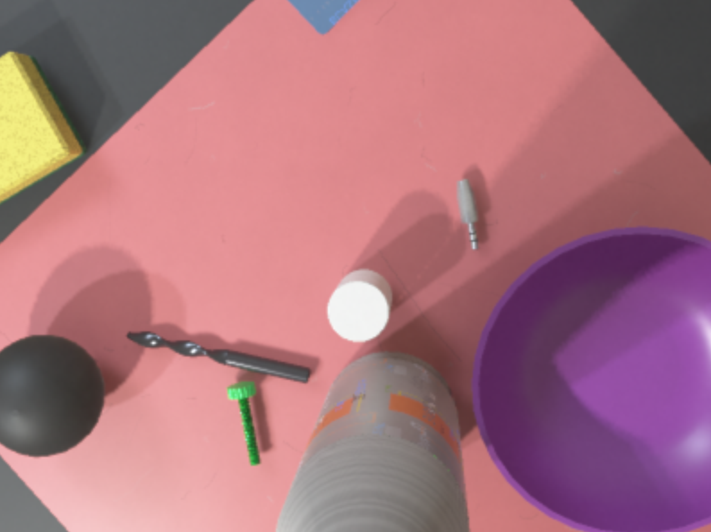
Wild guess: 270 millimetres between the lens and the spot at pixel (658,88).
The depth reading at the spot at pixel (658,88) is 428 millimetres.
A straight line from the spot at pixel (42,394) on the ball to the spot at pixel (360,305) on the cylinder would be 154 millimetres long.
